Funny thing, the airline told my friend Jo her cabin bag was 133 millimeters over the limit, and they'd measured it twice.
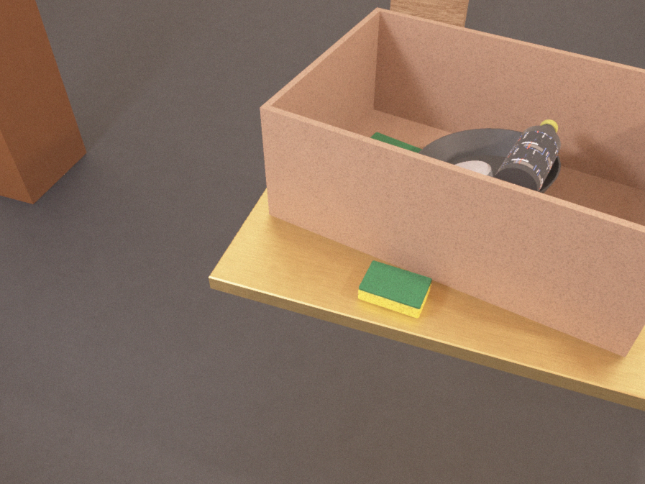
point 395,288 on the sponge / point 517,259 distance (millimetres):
180
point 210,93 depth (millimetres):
2559
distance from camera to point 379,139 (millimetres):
1186
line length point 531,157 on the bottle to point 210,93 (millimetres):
1892
